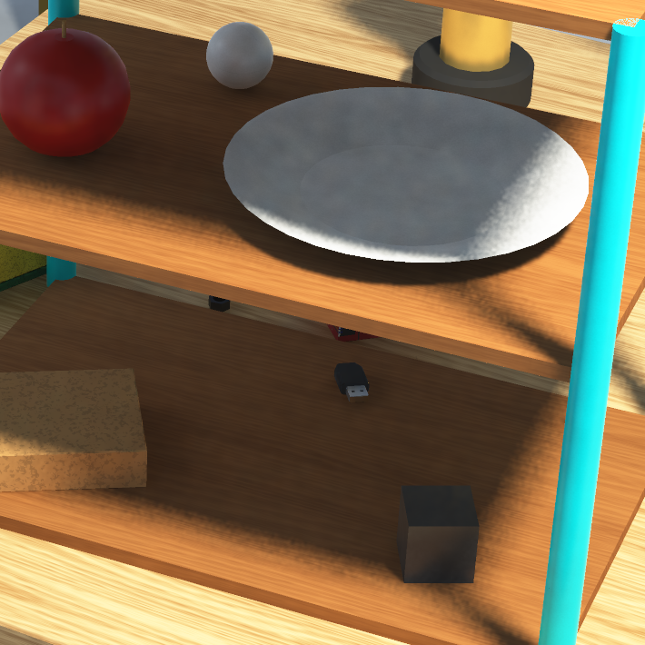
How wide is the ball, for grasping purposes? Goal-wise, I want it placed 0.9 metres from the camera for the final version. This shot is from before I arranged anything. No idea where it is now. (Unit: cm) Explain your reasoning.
Distance ≈ 164.1 cm
Opposite edges: (206, 55), (272, 55)
Size in pixels = 272 − 206 = 66 px
Focal length ≈ 2780 px
Actual size = distance × size in pixels / focal length = 164.1 × 66 / 2780 = 3.9 cm
